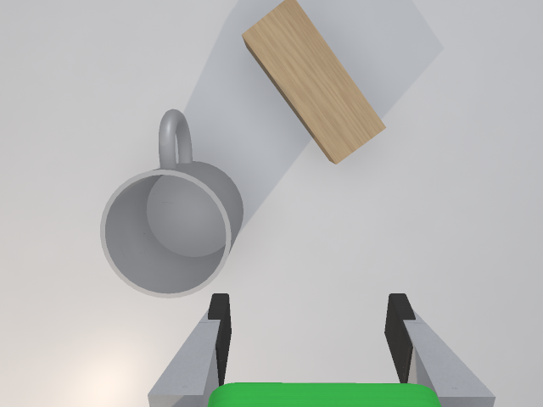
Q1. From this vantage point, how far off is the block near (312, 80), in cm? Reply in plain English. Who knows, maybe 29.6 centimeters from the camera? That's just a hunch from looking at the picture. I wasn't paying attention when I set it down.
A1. It's 28.3 centimeters away.

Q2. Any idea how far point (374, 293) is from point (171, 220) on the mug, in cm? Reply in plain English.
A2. Roughly 17.2 centimeters in a straight line.

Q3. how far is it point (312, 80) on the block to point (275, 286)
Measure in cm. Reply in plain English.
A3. roughly 16.3 centimeters

